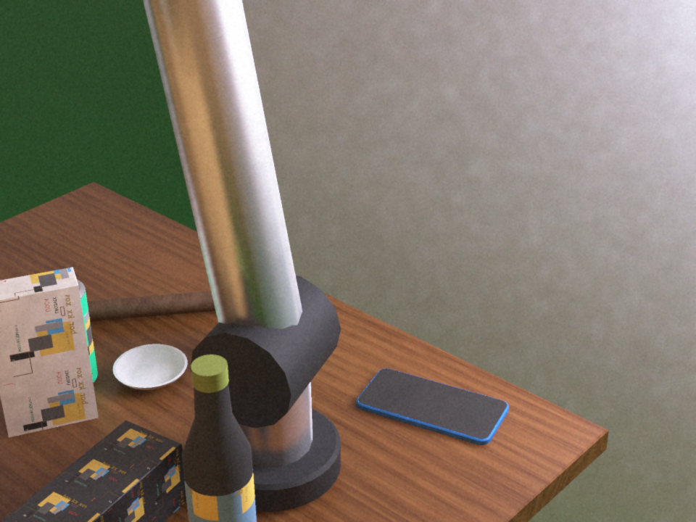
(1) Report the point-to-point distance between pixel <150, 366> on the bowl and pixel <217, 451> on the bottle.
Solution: 38.6 cm.
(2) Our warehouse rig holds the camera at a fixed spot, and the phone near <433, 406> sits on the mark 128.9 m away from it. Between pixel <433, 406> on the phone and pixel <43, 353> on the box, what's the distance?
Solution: 41.6 cm.
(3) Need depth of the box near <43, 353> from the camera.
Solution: 122.8 cm.
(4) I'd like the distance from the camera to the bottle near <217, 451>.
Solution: 99.9 cm.
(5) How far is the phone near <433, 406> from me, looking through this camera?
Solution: I think there's been a mix-up: it looks like 128.9 cm, not 128.9 m.
